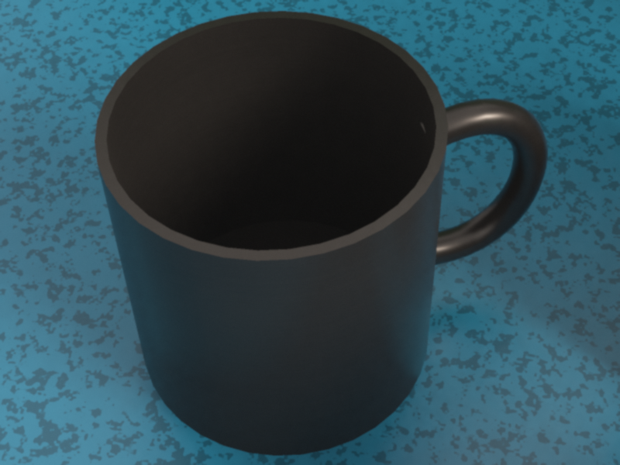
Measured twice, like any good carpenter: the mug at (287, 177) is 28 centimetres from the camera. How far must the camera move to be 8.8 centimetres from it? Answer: 19.2 centimetres
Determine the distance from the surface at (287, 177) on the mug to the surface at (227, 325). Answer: Approximately 7.1 centimetres
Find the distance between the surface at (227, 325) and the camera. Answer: Approximately 21.6 centimetres
